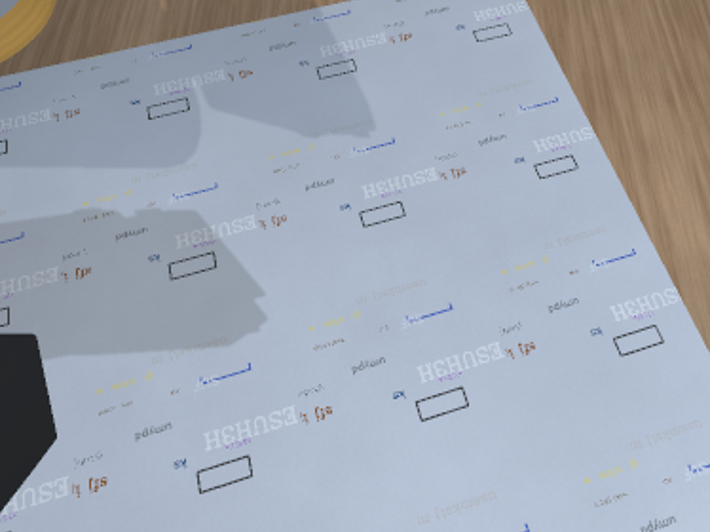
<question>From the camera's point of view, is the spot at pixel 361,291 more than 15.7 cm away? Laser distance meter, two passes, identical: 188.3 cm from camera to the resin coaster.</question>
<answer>yes</answer>
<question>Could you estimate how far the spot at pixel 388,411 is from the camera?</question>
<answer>about 17.4 cm</answer>
